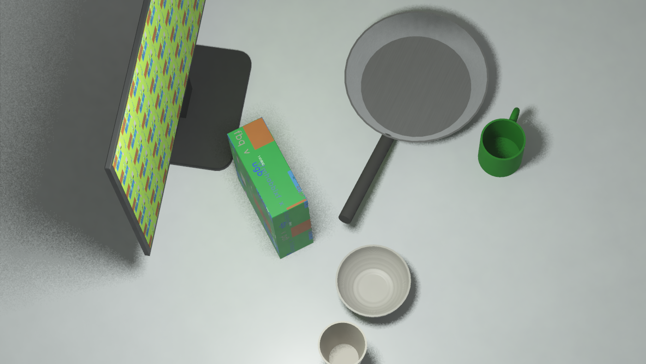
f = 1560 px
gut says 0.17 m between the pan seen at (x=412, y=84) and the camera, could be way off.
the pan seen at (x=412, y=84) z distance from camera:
2.62 m
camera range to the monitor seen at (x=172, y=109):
2.44 m
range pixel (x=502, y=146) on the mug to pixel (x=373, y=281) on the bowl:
0.32 m
